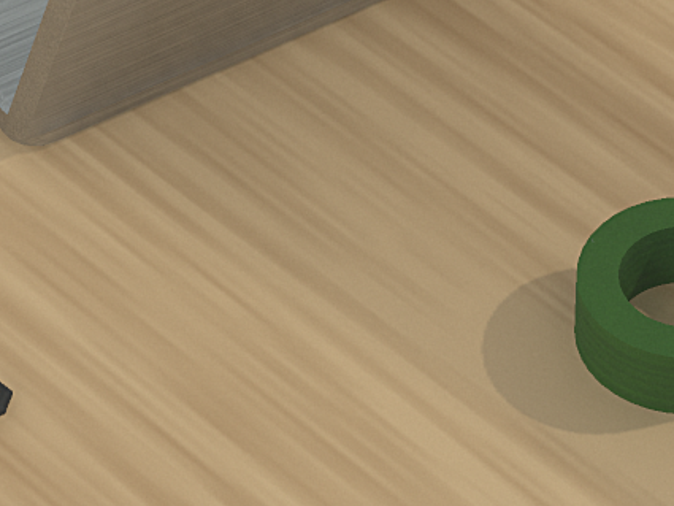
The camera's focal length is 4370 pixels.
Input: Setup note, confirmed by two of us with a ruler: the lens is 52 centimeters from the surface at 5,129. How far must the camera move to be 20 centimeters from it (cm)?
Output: 32 centimeters
